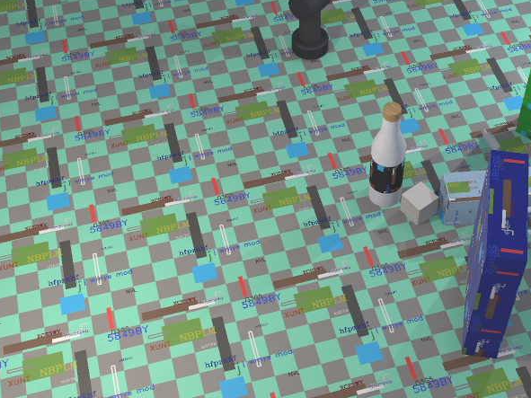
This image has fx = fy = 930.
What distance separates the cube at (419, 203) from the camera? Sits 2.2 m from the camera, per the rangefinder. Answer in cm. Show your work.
Distance from the camera ≈ 220.0 cm, as given
So the depth is 220.0 cm.
